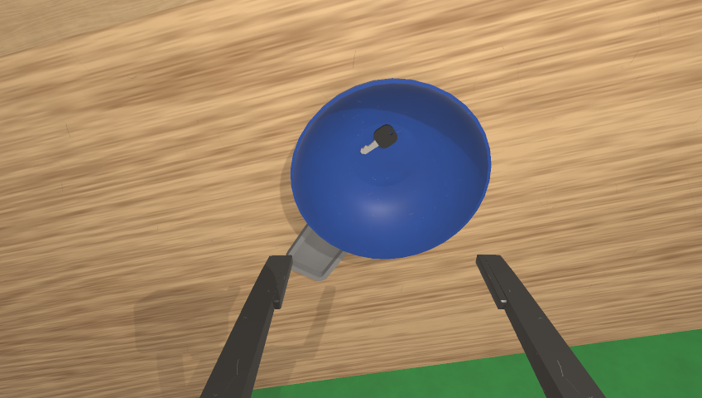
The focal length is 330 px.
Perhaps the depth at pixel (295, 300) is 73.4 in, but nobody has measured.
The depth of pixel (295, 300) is 20.2 in.
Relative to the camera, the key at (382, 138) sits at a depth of 14.6 in.
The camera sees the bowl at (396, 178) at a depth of 15.8 in.
